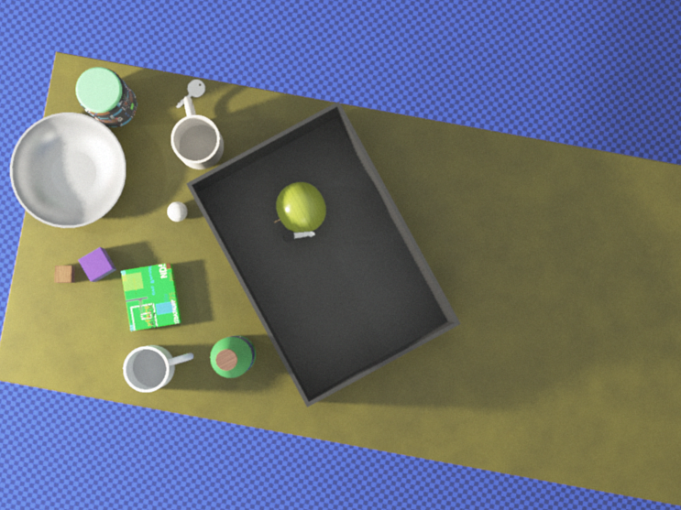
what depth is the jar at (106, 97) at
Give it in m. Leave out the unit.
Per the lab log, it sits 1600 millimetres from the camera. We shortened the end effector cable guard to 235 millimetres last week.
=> 1.6
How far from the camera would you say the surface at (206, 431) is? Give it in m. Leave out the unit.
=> 2.37
